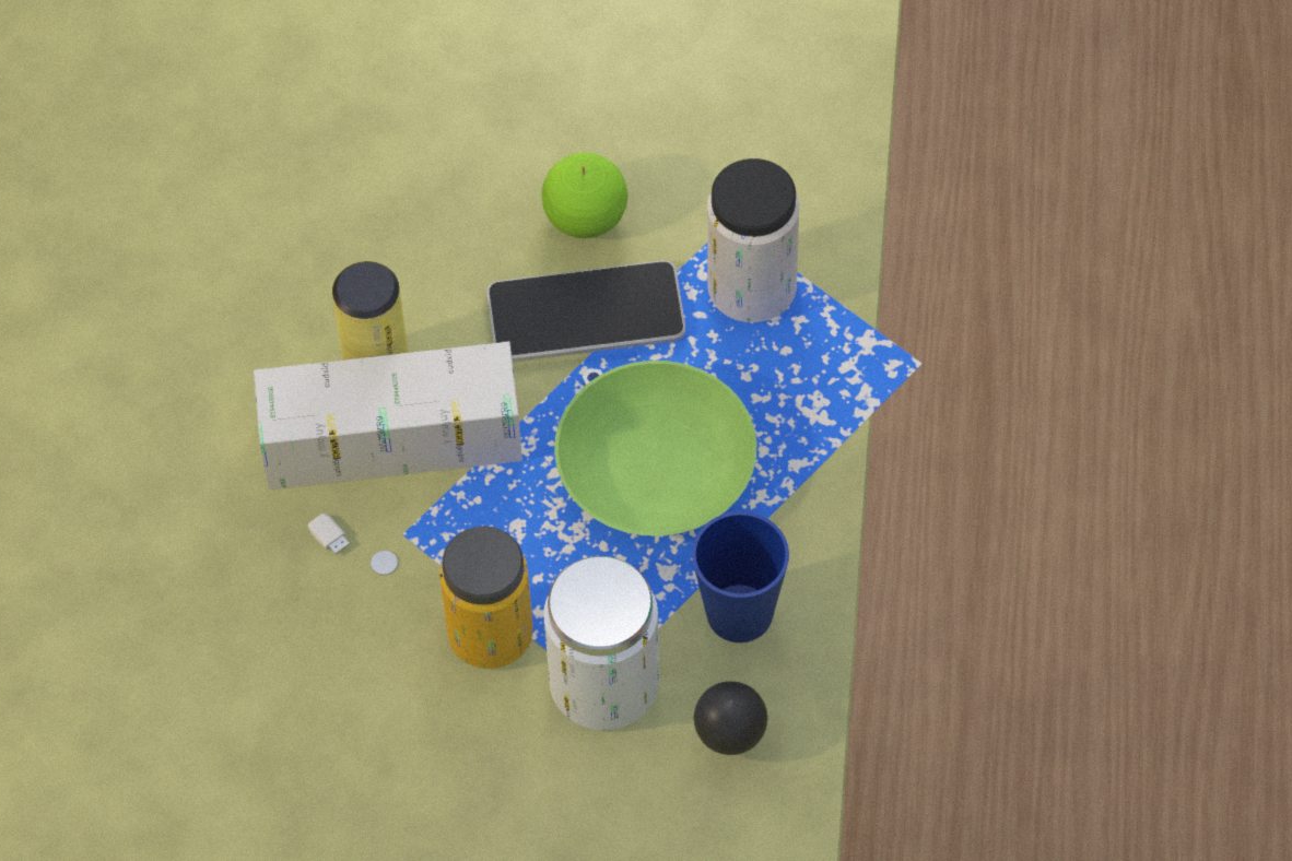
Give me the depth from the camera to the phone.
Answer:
3.17 m
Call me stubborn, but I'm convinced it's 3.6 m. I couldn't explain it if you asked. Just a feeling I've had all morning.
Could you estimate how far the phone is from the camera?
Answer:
3.17 m
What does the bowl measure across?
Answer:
0.16 m
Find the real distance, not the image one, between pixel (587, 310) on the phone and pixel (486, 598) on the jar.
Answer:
0.35 m
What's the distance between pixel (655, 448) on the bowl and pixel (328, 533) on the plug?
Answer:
0.27 m
